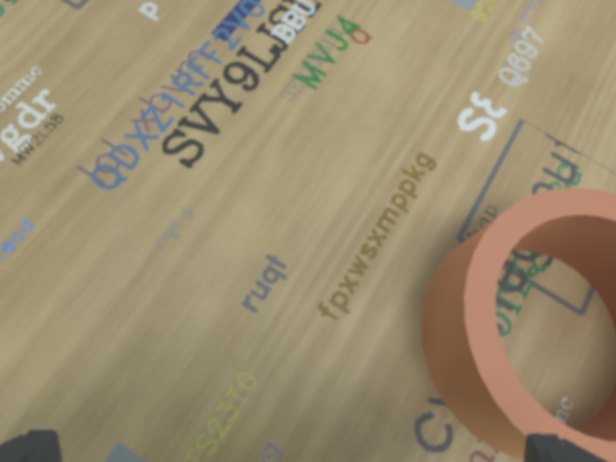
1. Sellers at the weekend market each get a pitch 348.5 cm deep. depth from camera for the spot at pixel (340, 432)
About 20.5 cm.
